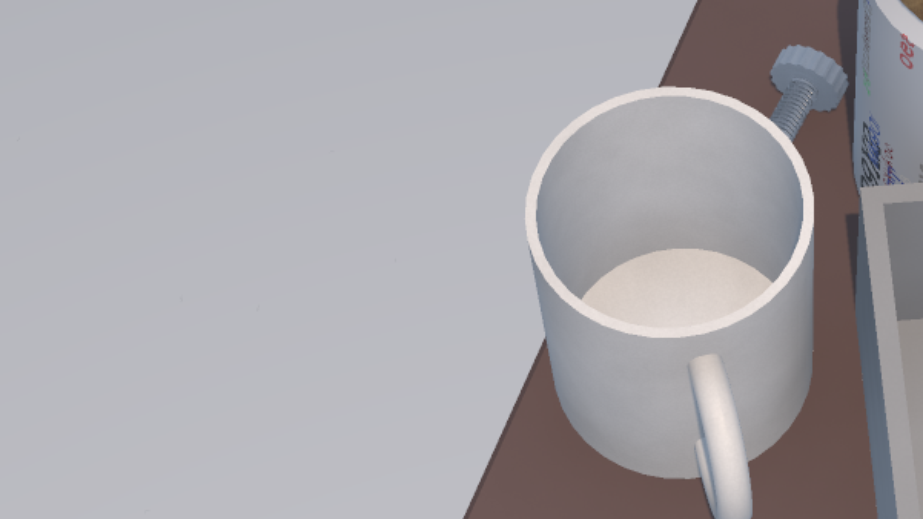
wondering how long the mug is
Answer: Roughly 11.8 centimeters
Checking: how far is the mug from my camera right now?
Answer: Roughly 80.9 centimeters
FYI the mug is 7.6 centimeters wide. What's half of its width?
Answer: 3.8 centimeters
